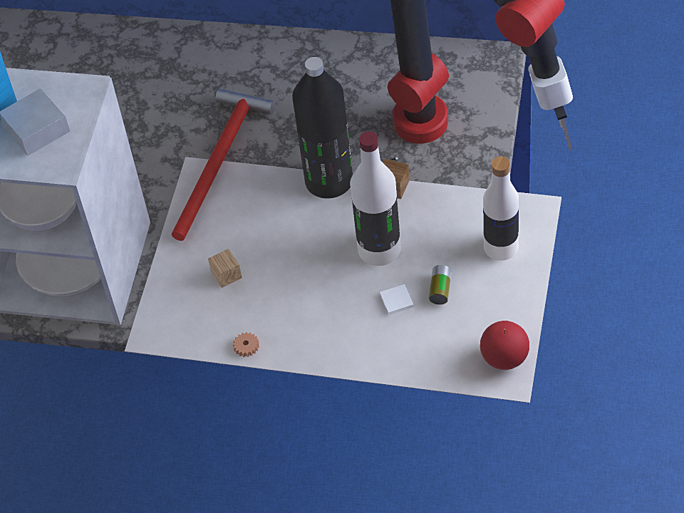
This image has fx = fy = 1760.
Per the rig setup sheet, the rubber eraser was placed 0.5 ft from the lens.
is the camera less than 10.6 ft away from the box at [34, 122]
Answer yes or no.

yes

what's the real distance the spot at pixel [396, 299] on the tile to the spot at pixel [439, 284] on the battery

0.3 ft

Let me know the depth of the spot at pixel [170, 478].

12.6 ft

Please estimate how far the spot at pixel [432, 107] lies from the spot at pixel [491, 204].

1 ft

